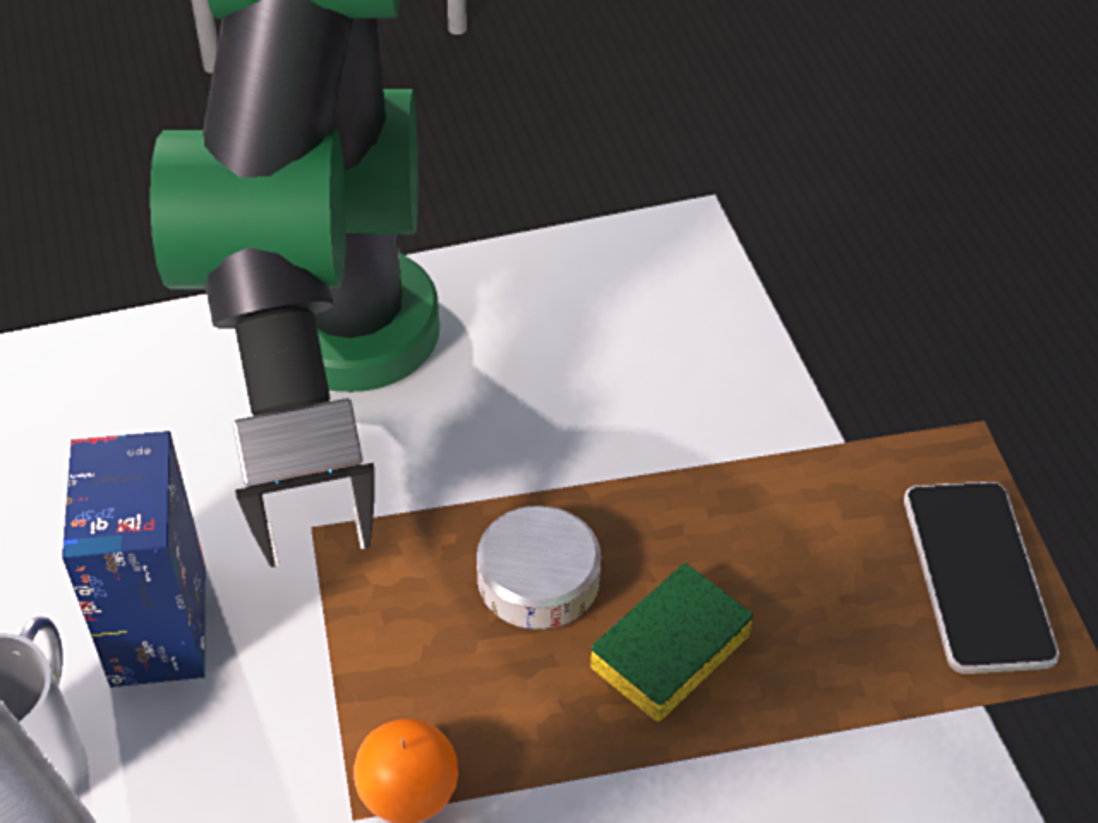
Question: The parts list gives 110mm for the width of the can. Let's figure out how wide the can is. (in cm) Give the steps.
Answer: True size ≈ 11.0 cm (your figure)
No estimate is needed, so the answer is 11.0 cm.
